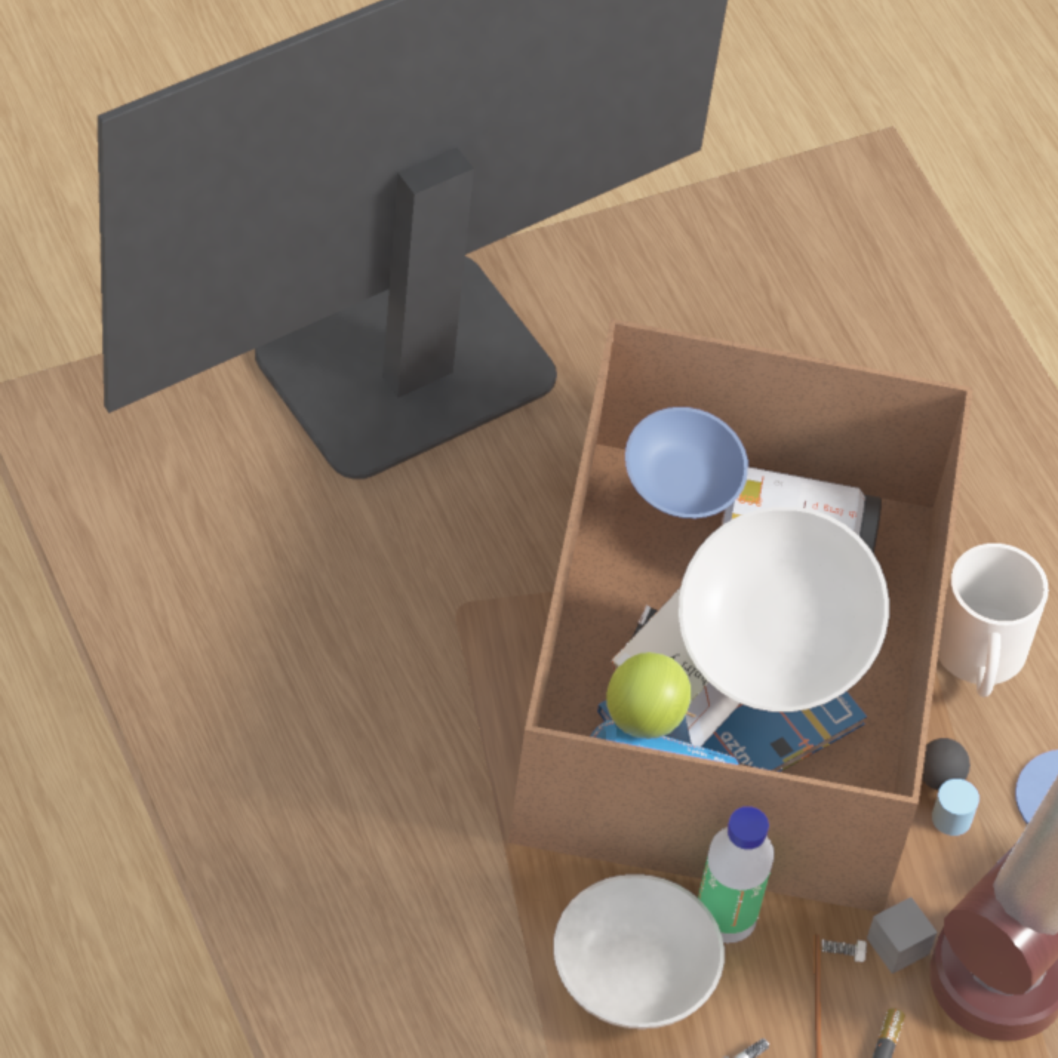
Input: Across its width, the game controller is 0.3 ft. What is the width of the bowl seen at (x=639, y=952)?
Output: 0.4 ft
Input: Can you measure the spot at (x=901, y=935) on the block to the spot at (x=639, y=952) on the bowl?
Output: 0.7 ft
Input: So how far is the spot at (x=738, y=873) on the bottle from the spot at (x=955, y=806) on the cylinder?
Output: 0.7 ft
